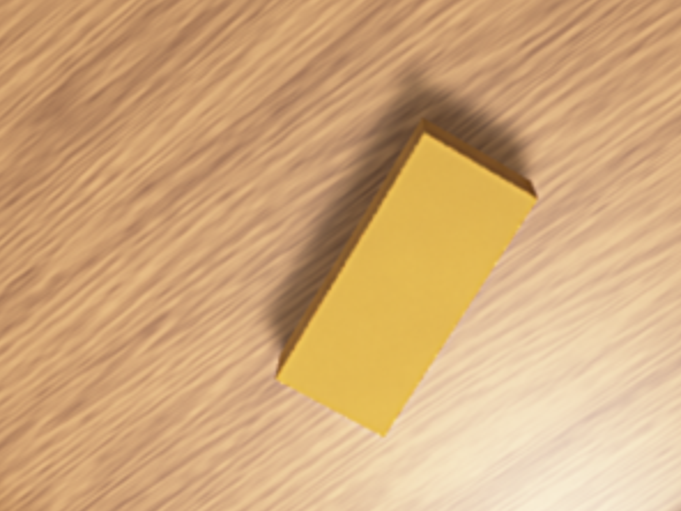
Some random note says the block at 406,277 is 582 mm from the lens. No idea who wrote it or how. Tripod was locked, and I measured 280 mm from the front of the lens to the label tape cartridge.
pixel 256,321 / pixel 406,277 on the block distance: 54 mm
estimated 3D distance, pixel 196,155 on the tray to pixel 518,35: 100 mm
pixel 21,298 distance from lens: 426 mm
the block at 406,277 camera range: 398 mm
